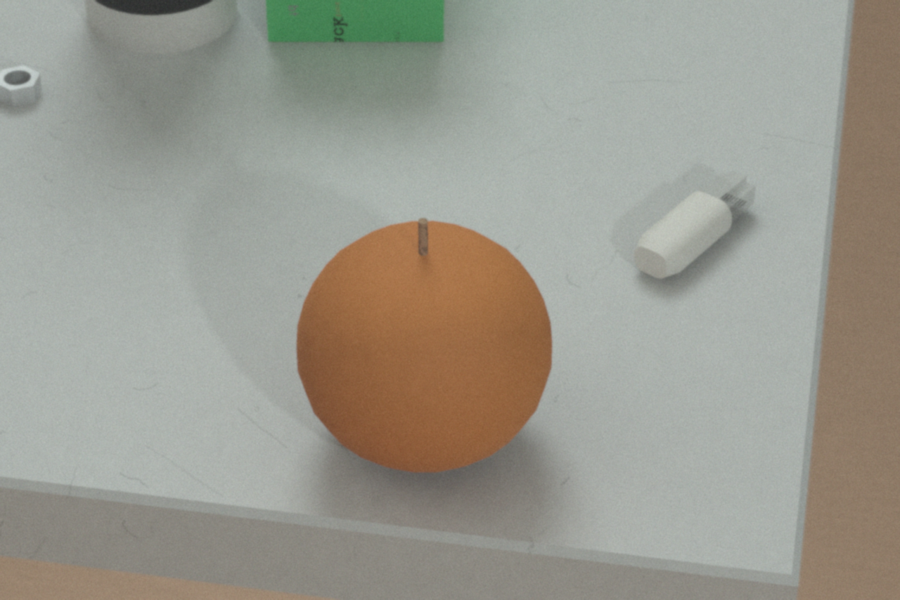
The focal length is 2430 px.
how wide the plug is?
1.5cm
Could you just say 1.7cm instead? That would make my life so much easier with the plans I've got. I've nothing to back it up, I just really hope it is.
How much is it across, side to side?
1.5cm
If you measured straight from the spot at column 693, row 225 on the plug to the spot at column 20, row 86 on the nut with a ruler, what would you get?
22.5cm
